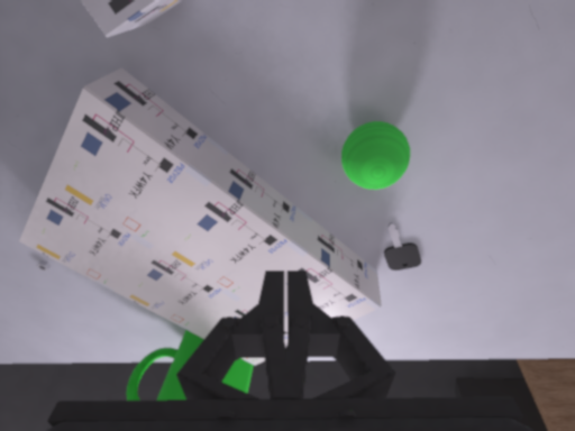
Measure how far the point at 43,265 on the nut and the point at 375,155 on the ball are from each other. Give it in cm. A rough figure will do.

33 centimeters.

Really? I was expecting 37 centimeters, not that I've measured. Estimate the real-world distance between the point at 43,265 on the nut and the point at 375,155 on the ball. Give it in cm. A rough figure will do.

33 centimeters.

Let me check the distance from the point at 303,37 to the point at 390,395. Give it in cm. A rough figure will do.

217 centimeters.

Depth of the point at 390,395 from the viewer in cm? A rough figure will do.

189 centimeters.

